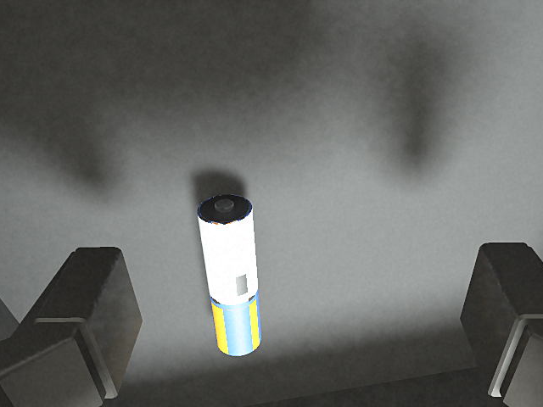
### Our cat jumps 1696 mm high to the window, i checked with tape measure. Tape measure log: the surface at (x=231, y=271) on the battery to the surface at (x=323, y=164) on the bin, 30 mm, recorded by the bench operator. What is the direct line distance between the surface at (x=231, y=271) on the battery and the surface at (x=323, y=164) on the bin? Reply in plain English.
30 mm

